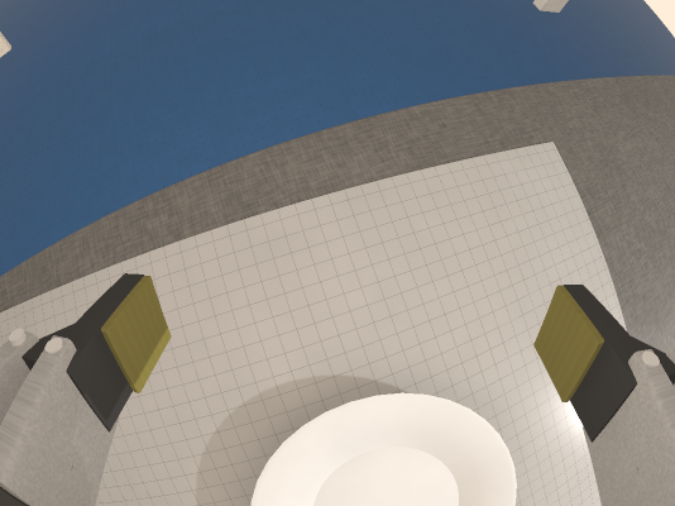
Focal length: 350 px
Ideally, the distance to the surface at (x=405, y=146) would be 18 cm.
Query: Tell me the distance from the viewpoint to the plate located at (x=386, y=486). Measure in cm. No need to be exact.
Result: Depth: 18 cm.
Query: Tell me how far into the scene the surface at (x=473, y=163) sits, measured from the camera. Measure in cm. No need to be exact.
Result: 24 cm or so.
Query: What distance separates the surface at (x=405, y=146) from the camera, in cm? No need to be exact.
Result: Around 24 cm.
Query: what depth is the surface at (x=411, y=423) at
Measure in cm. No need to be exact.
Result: Its depth is about 19 cm.
